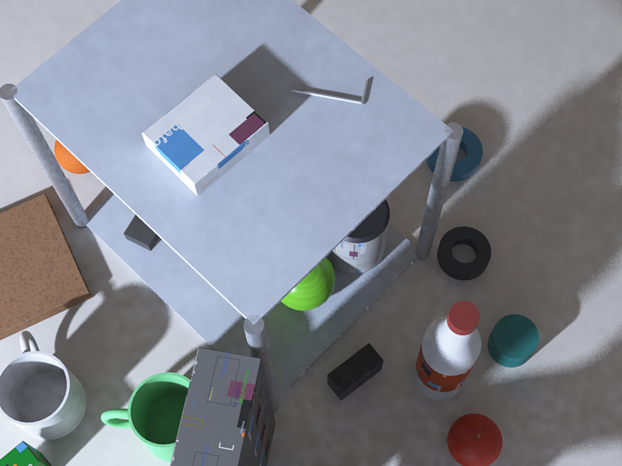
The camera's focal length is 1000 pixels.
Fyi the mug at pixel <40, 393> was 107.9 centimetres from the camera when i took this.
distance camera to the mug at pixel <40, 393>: 107.9 centimetres
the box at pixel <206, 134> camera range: 83.9 centimetres
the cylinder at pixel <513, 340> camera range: 106 centimetres
